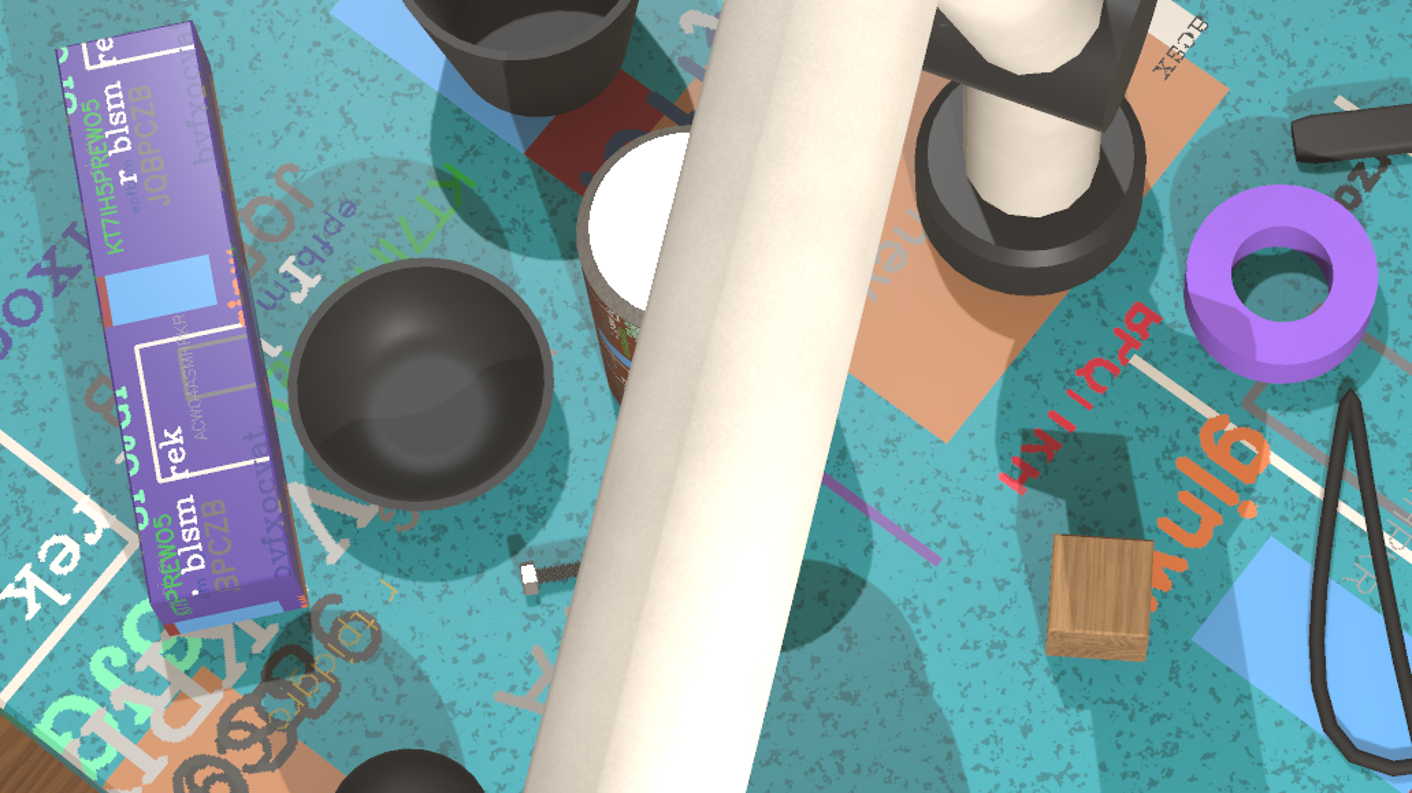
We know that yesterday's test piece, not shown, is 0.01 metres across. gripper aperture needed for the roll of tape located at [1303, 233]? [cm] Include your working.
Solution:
Depth ~ 142.8 cm
Edges: (1186, 263), (1372, 304)
Size in pixels = sqrt((1372 - 1186)**2 + (304 - 263)**2) = 190 px
Focal length ~ 4570 px
Physical size = depth * size in pixels / focal length = 142.8 * 190 / 4570 = 5.9 cm
